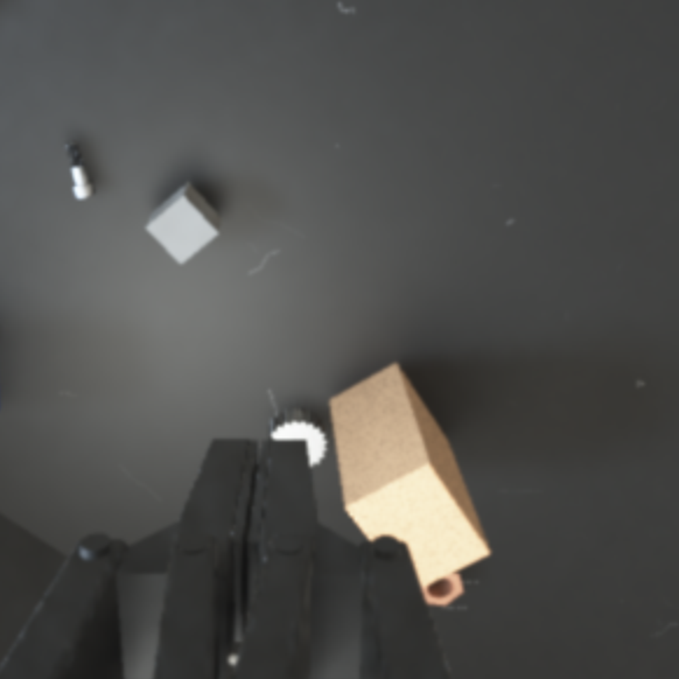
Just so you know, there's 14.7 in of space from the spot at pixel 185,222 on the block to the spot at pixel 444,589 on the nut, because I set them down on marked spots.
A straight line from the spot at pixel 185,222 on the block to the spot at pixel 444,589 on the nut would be 14.7 in long.
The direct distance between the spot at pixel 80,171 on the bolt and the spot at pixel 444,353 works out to 10.7 in.
